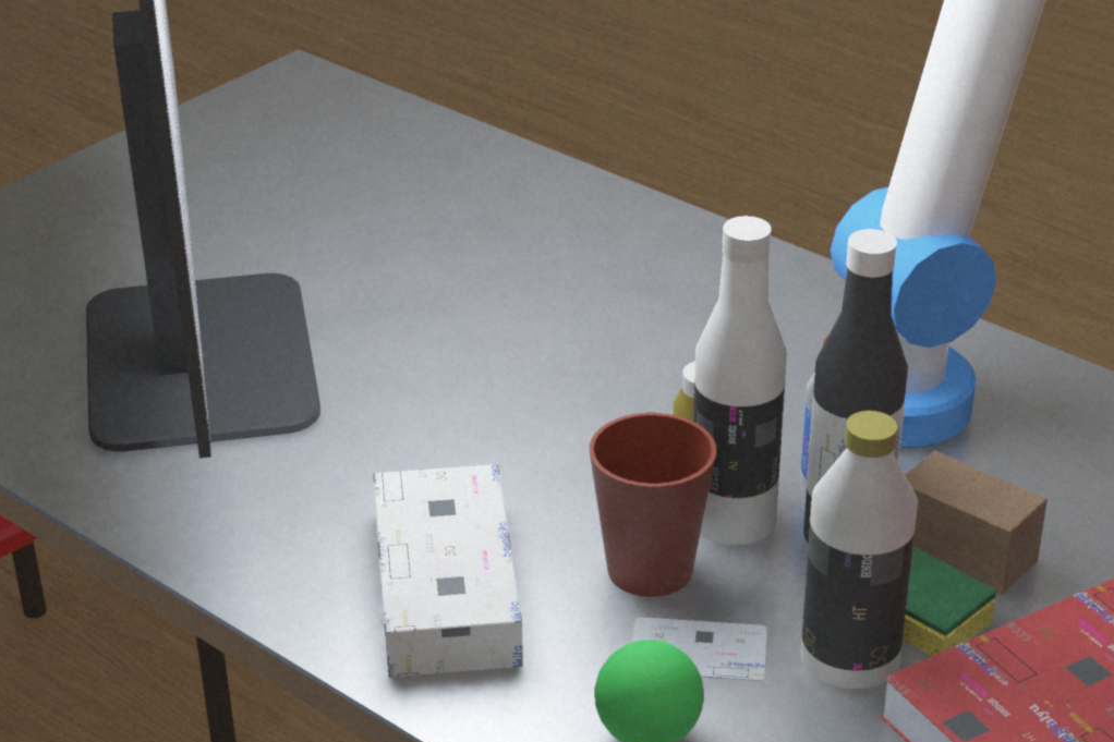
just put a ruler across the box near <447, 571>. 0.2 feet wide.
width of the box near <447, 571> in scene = 0.2 feet
